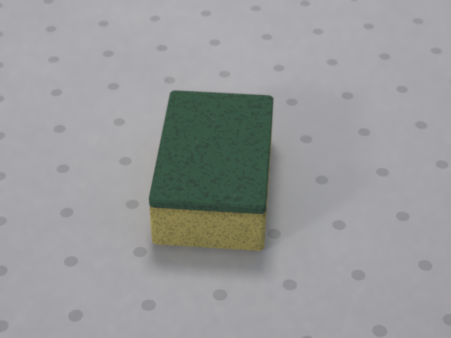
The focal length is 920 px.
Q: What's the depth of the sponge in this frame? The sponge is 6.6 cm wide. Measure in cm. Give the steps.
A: Physical size ≈ 6.6 cm (as stated)
Edge pixels: (155, 166), (268, 173)
Apparent size = √((268 − 155)² + (173 − 166)²) = 113 px
Distance from the camera = focal length × physical size / apparent size = 920 × 6.6 / 113 = 53.7 cm
